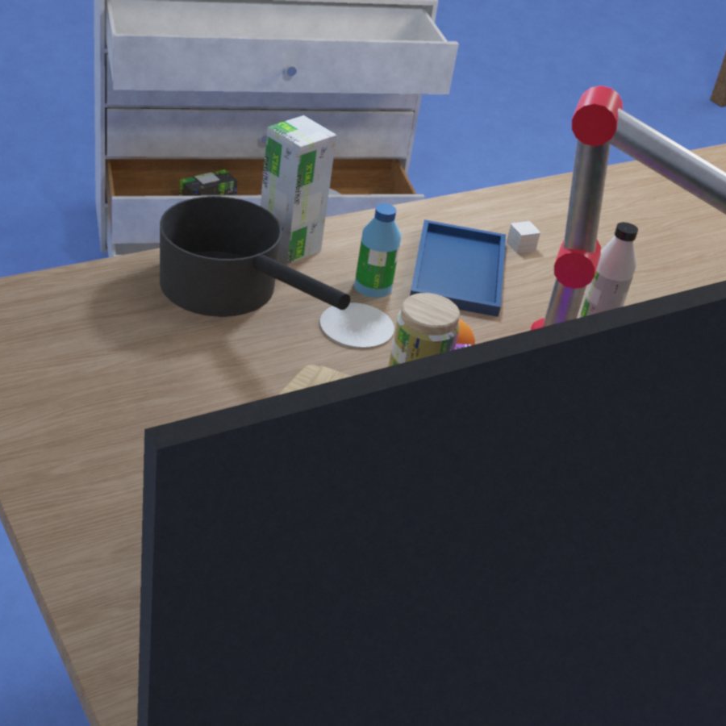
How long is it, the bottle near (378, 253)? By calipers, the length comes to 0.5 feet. Based on your figure, 0.5 feet.
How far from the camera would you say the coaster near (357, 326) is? 5.9 feet.
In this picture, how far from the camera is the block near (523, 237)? 6.6 feet.
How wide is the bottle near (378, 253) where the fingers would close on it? 0.2 feet wide.
